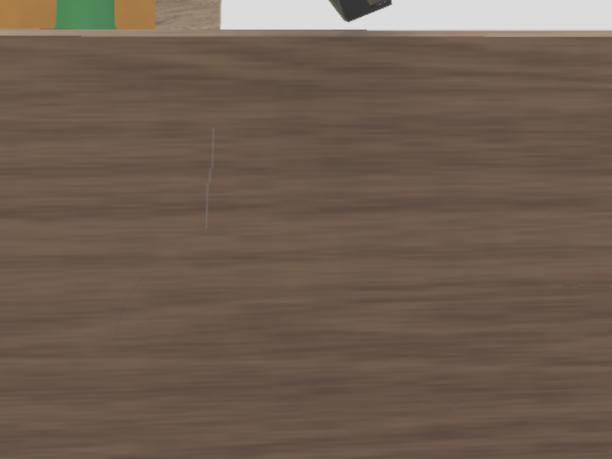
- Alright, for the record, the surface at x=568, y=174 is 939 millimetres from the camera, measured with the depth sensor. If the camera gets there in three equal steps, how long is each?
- 313 millimetres
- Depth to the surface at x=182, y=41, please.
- 884 millimetres
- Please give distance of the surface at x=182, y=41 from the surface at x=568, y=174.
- 177 millimetres
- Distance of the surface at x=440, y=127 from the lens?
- 920 millimetres
